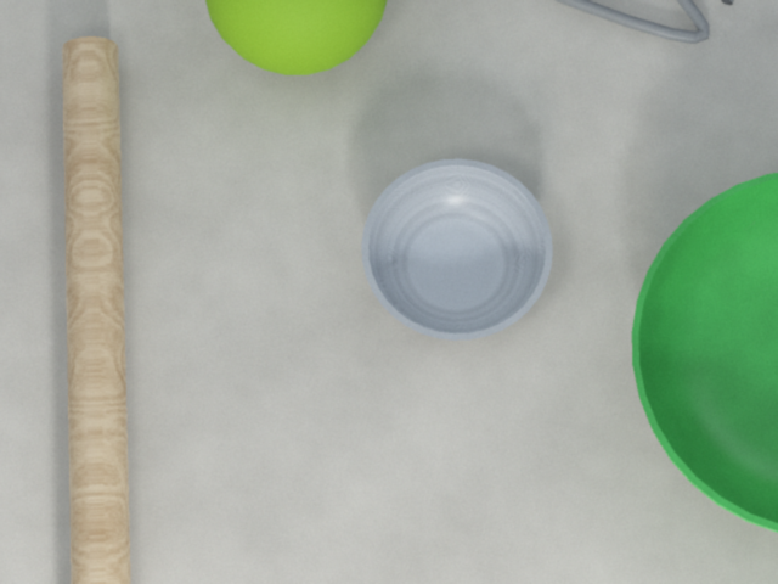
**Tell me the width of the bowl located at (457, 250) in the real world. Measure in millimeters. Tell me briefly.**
roughly 81 mm

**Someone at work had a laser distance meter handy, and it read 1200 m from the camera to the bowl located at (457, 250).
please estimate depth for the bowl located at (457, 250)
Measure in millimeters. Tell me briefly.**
Roughly 1199 mm. The 1200 m figure must have the wrong number or unit.

